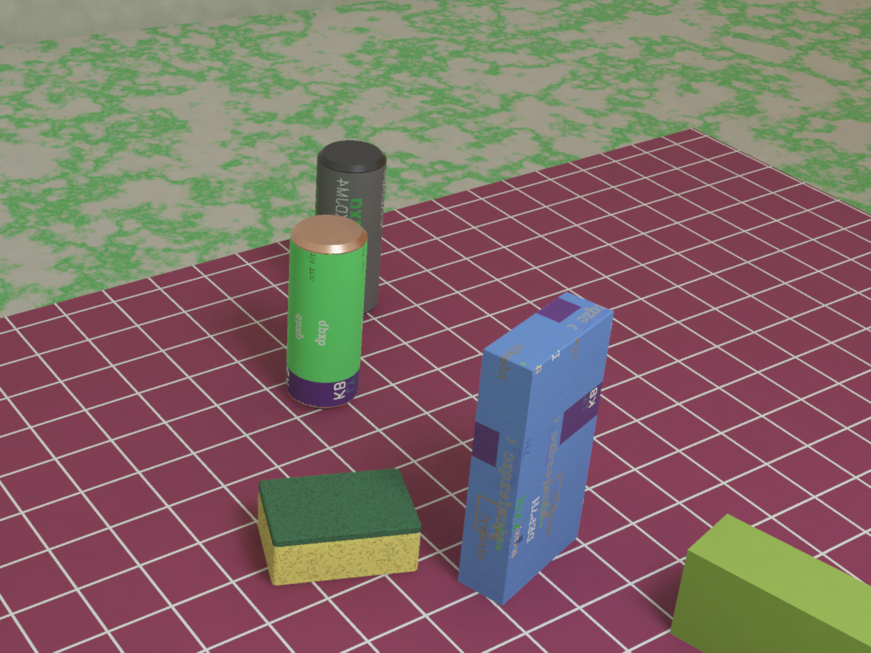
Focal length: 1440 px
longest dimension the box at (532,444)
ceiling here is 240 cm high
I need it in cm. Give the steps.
Depth: about 84.7 cm
Opposite edges: (504, 603), (553, 301)
Apparent size = sqrt((553 - 504)^2 + (603 - 301)^2) = 306 px
Real size = depth * apparent size / focal length = 84.7 * 306 / 1440 = 18.0 cm
